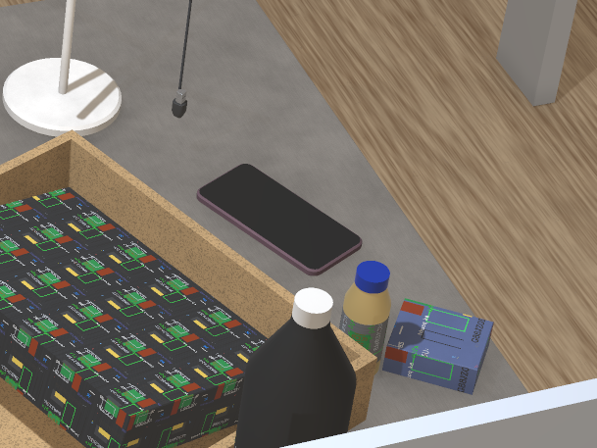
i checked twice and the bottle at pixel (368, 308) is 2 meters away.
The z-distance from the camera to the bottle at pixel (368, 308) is 2 meters.
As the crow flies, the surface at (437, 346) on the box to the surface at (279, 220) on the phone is 0.17 meters.
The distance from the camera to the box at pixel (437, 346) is 2.04 meters.
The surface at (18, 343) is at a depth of 1.92 meters.
